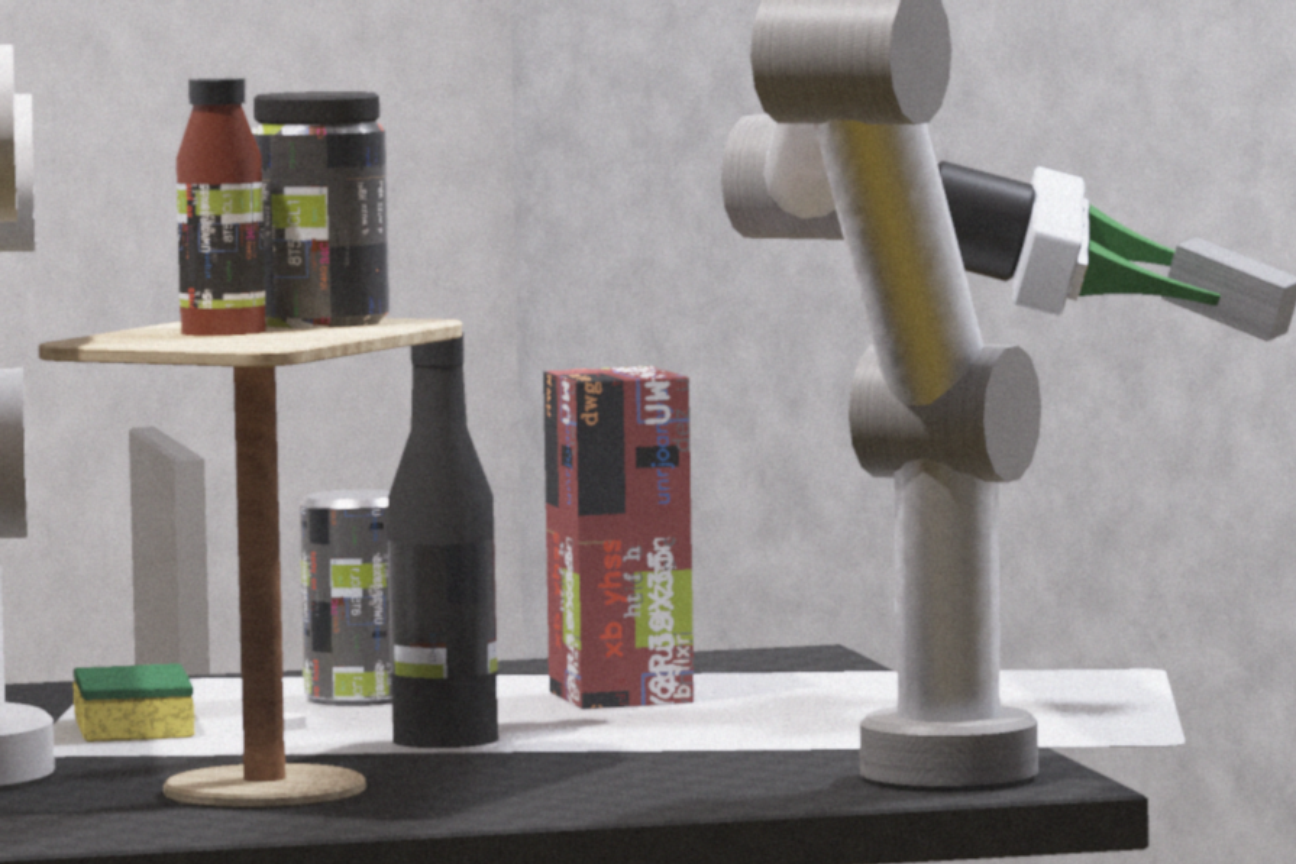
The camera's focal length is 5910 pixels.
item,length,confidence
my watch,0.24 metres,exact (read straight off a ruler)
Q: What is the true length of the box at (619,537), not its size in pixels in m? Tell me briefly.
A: It measures roughly 0.2 metres.
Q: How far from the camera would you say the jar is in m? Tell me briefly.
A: Around 3.1 metres.
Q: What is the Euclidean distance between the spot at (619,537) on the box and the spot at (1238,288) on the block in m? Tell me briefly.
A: That's roughly 0.4 metres.
